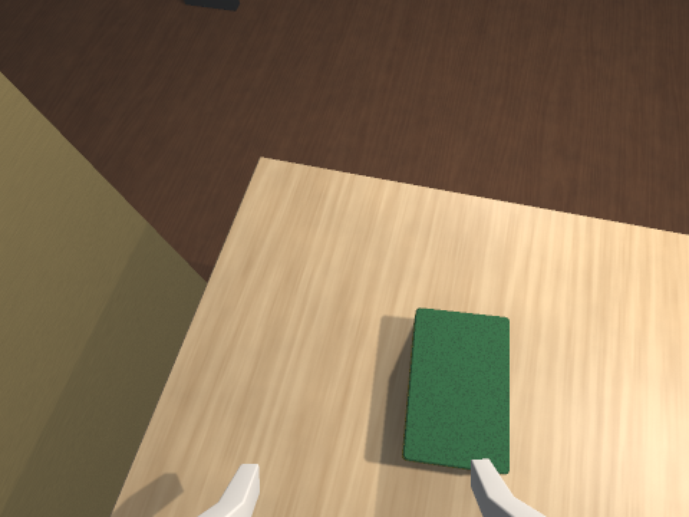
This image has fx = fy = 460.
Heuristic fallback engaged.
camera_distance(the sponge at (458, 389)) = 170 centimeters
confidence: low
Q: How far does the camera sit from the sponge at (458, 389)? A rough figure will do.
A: 33 centimeters
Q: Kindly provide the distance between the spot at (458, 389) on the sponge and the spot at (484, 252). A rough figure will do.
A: 14 centimeters
